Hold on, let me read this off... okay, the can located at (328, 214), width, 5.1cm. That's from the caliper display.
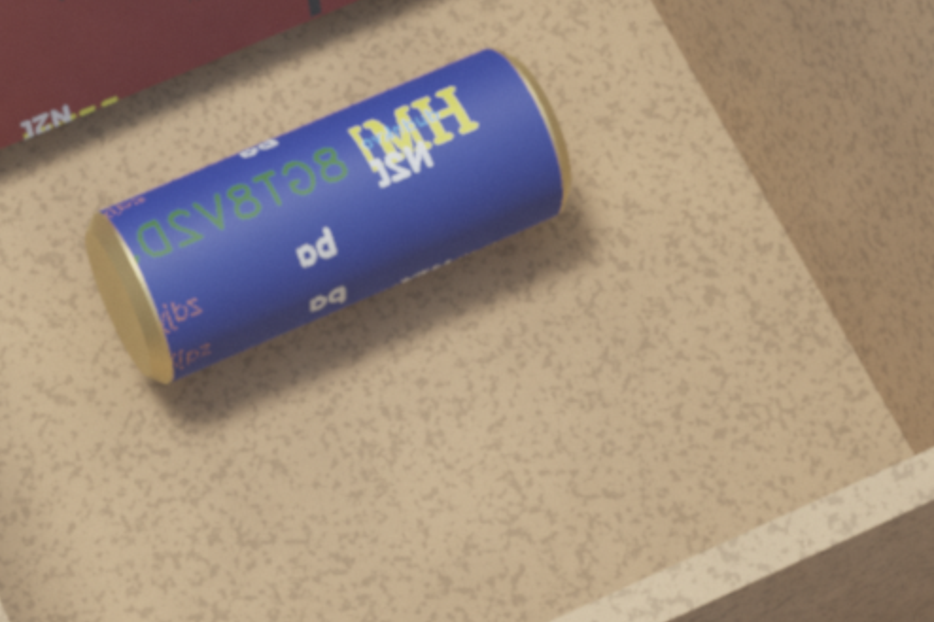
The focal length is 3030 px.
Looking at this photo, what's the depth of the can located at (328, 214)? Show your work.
Real size = 5.1 cm (given)
Opposite edges: (295, 129), (366, 295)
Size in the image = √((366 − 295)² + (295 − 129)²) = 181 px
Depth = focal length × real size / size in the image = 3030 × 5.1 / 181 = 85.4 cm
